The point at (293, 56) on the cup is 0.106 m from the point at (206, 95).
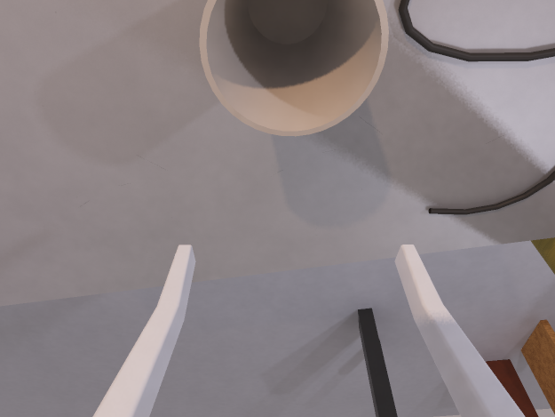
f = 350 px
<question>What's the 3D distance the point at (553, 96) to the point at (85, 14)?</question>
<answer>0.473 m</answer>
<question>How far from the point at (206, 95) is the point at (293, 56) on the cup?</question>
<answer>0.106 m</answer>
